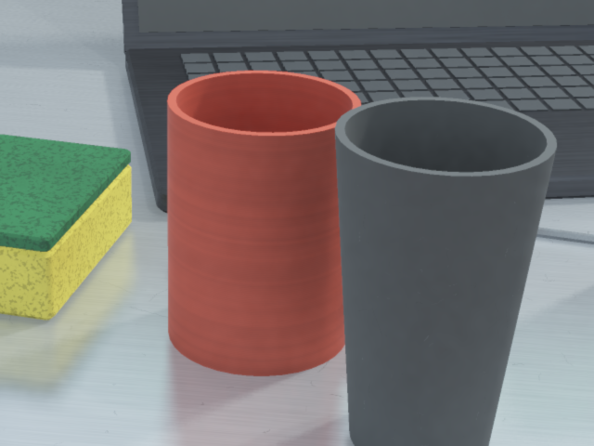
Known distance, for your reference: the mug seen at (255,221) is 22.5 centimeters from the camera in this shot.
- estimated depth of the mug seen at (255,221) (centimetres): 22.5
